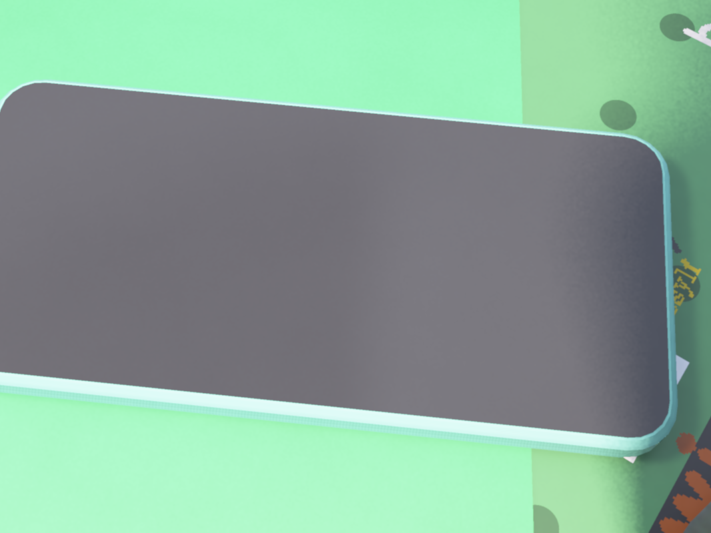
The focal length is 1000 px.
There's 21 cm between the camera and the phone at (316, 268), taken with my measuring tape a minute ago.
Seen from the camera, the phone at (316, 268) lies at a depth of 21 cm.
